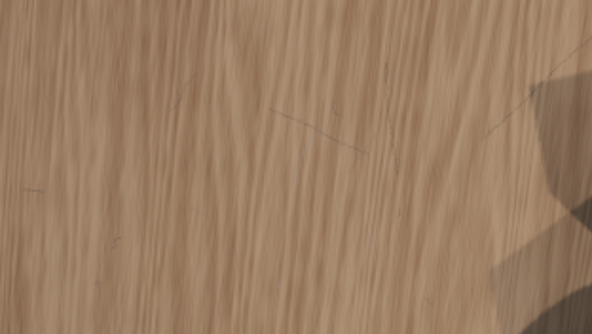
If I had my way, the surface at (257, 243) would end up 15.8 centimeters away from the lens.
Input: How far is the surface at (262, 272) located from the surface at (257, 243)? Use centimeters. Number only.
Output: 1
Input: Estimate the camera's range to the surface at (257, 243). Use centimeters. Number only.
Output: 24.1
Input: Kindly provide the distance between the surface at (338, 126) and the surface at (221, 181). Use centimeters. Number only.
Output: 4.2
